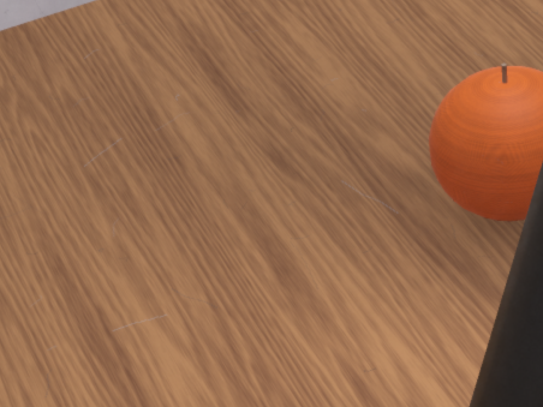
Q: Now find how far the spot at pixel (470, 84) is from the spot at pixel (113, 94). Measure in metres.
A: 0.256m
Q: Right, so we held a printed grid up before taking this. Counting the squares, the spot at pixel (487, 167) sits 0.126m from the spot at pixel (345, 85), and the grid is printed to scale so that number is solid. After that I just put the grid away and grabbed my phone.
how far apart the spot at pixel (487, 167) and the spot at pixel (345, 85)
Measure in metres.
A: 0.126m
